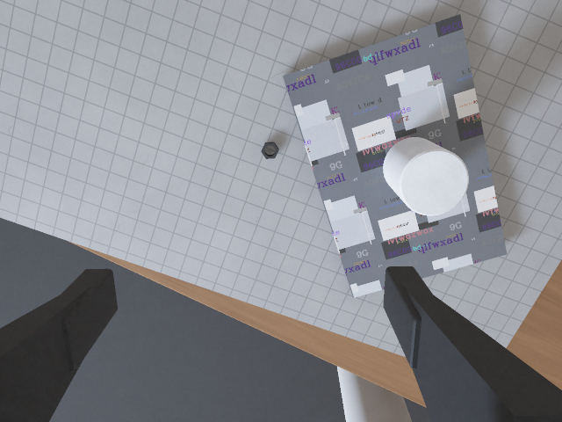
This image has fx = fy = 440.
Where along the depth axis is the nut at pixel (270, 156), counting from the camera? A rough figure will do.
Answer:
37 centimetres
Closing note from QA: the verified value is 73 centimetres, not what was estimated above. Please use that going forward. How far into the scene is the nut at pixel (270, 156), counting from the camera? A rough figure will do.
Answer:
73 centimetres
